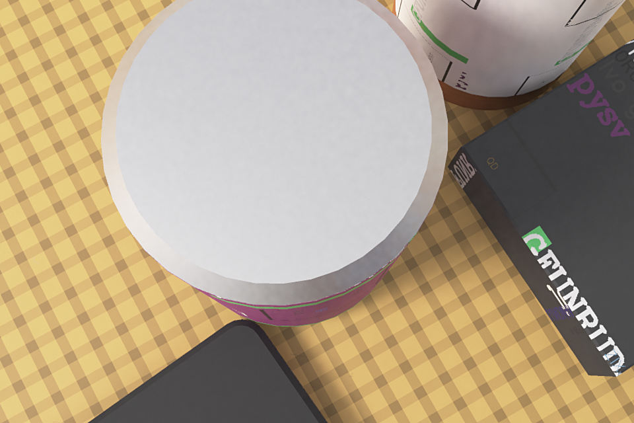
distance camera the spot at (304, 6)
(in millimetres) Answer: 179 mm
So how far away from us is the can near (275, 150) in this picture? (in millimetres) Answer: 174 mm
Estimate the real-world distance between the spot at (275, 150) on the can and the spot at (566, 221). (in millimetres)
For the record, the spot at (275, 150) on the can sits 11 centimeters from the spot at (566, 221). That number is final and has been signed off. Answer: 110 mm
